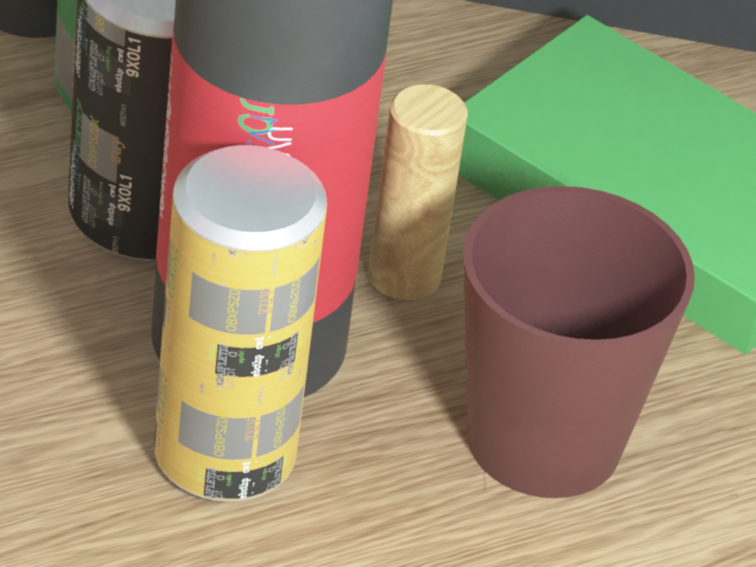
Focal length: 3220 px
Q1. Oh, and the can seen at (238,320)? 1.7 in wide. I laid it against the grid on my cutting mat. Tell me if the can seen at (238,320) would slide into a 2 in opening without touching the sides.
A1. Yes.

